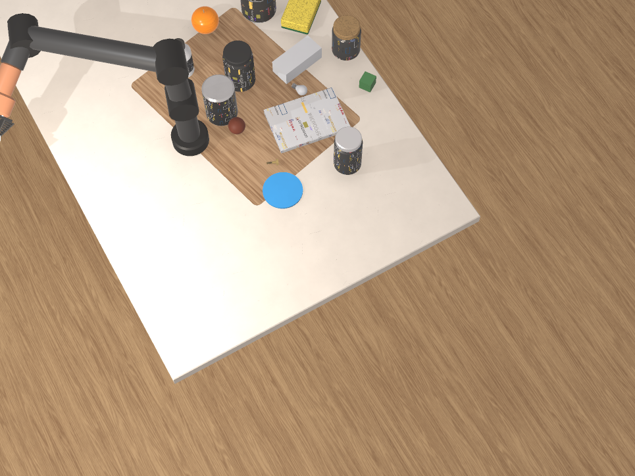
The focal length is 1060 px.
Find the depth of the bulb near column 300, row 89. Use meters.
The bulb near column 300, row 89 sits about 2.47 meters away.
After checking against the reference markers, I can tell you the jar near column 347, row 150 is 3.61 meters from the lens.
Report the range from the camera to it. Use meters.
3.61 meters, going by the figure you gave.
